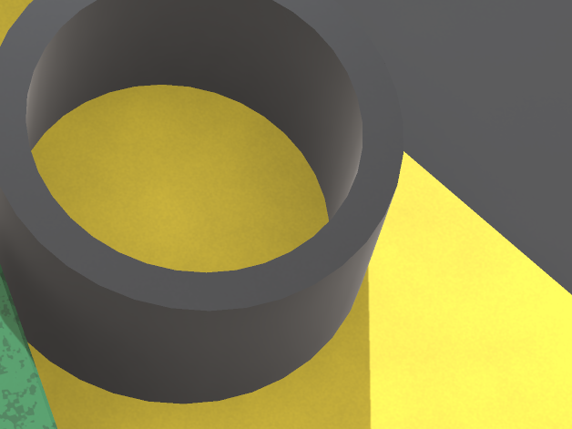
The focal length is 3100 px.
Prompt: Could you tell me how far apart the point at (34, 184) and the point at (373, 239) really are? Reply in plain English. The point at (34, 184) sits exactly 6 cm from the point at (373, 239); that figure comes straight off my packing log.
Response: The segment joining the point at (34, 184) and the point at (373, 239) has a length of 6 cm.

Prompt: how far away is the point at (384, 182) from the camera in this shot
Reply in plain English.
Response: The distance between the lens and the point at (384, 182) is 53.8 cm.

